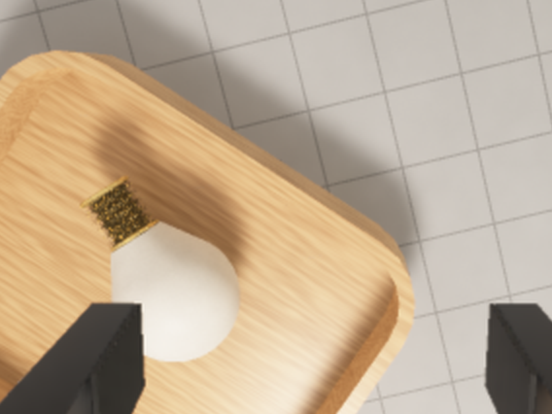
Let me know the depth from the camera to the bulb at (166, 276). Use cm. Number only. 33.7
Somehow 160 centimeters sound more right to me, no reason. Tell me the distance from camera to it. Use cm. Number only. 33.7
